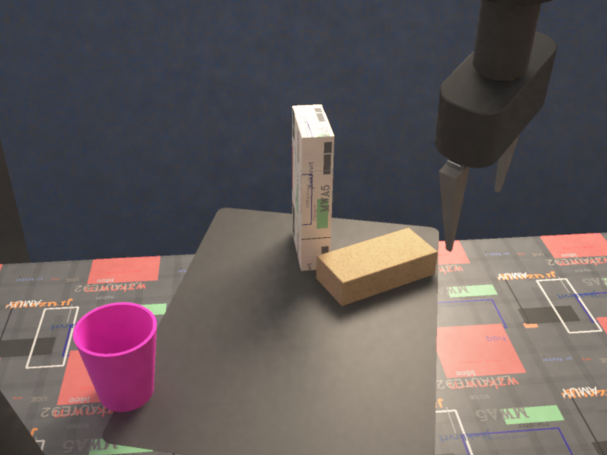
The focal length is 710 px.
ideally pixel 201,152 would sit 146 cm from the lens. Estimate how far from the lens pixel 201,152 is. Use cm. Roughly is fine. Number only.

120

